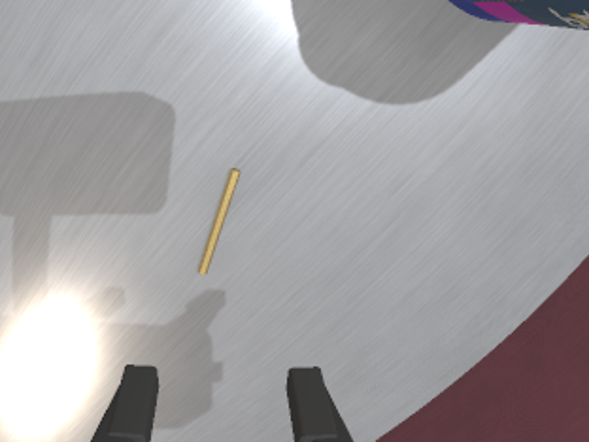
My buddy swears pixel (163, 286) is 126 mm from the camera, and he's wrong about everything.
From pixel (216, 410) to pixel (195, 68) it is 159 mm.
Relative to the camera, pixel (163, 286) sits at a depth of 164 mm.
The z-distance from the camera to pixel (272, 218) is 159 mm.
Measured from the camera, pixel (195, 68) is 132 mm away.
